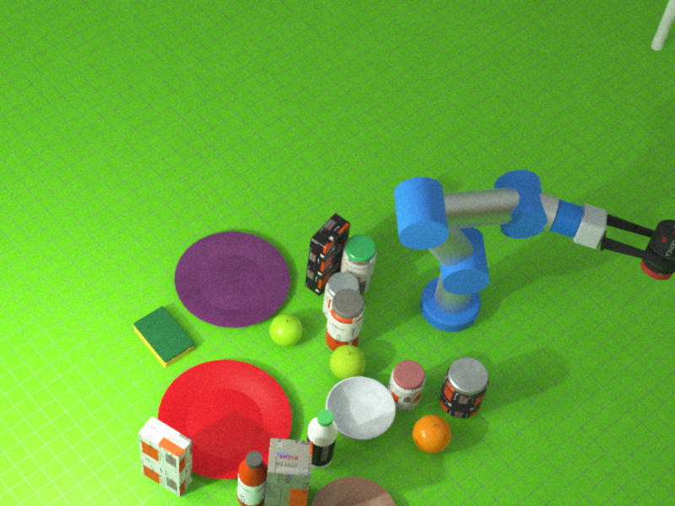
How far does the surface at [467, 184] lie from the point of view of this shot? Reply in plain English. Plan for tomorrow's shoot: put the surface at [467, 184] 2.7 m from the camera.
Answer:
Roughly 3.05 m from the viewpoint.
